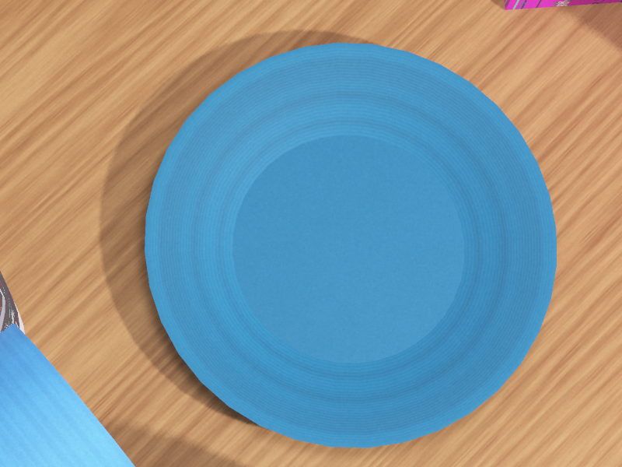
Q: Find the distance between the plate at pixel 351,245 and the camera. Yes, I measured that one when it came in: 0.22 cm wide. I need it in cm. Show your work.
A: 0.22 cm can't be right, so I'll go by the picture.
True size ≈ 21.8 cm
Edges: (145, 239), (556, 250)
Size in the image = √((556 − 145)² + (250 − 239)²) = 411 px
Focal length ≈ 1880 px
Distance from the camera = focal length × true size ÷ size in the image = 1880 × 21.8 ÷ 411 = 99.7 cm
